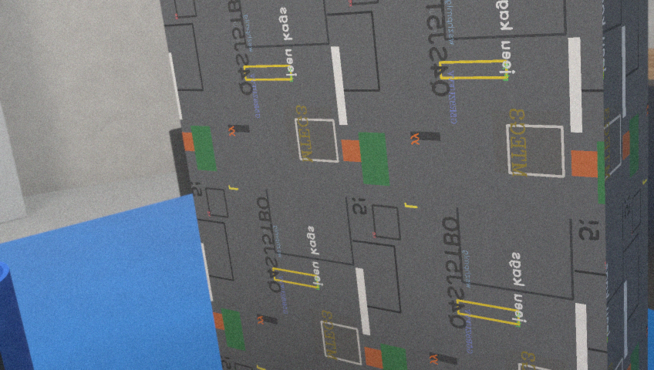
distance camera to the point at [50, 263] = 73.5cm
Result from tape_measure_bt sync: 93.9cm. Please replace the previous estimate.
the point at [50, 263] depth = 93.9cm
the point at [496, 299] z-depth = 36.3cm
